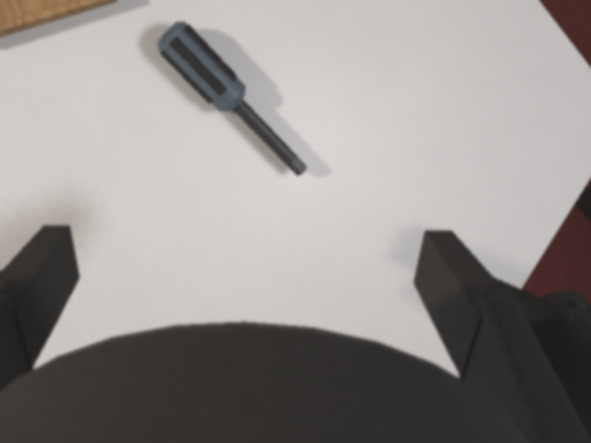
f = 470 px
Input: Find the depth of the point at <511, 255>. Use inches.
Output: 14 inches, roughly.
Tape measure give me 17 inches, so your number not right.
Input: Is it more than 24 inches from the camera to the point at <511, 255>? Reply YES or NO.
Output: NO
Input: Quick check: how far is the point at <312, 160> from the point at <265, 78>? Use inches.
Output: Straight line: 3 inches.
